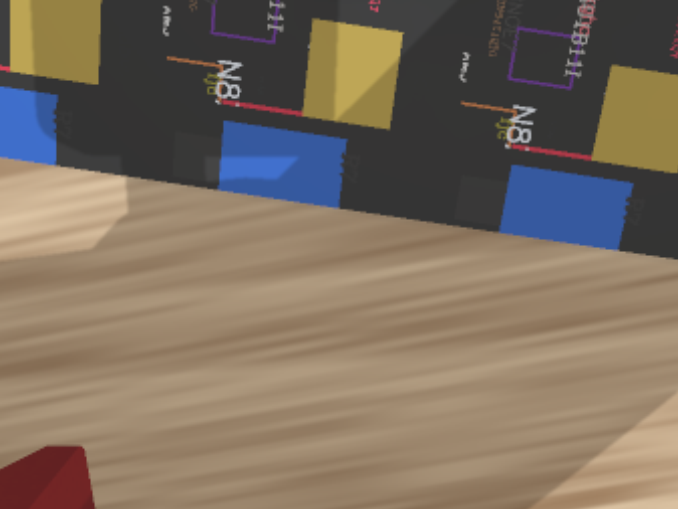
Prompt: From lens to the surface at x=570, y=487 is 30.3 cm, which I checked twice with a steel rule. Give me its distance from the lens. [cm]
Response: 30.3 centimetres

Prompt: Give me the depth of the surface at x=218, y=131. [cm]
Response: 25.8 centimetres

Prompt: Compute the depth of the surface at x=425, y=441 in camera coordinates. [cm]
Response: 30.2 centimetres

